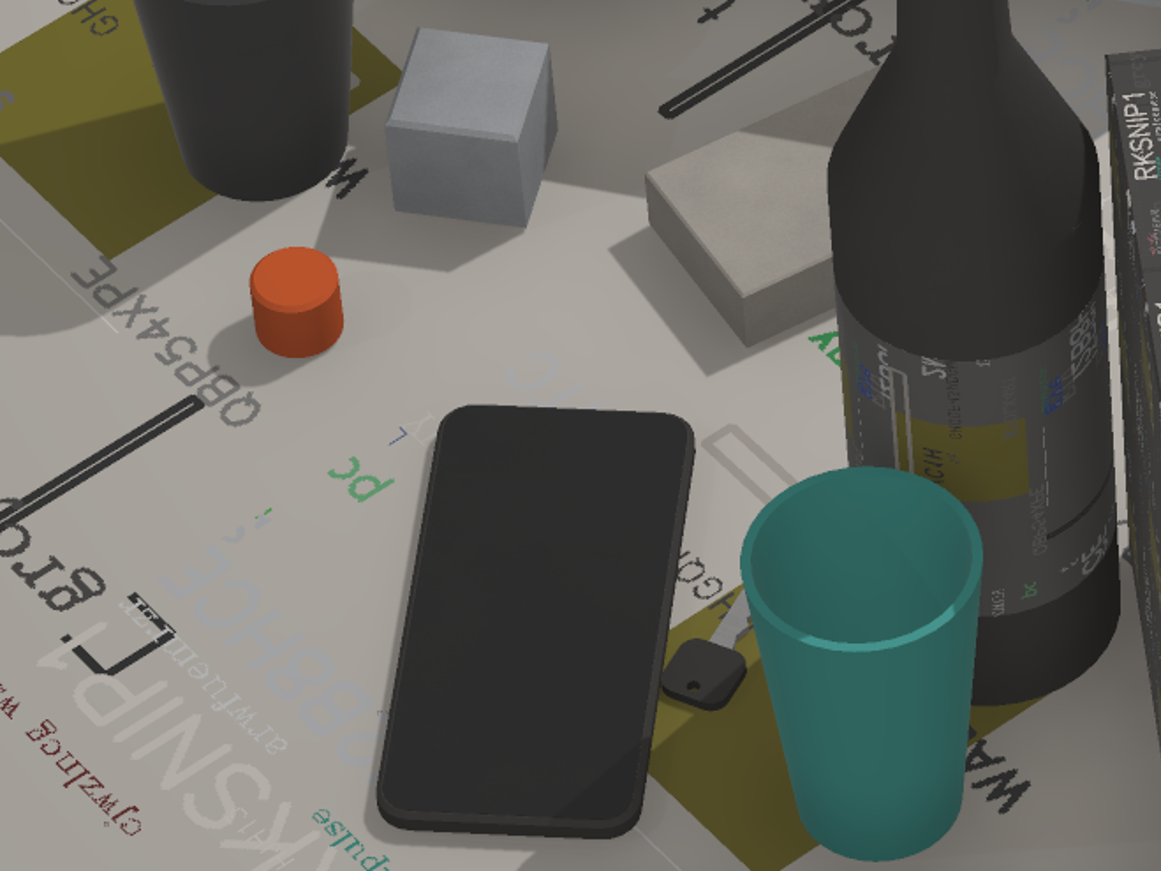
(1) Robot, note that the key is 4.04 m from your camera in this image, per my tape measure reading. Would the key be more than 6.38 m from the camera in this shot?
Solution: no
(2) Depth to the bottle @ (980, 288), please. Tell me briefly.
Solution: That's 3.86 m.
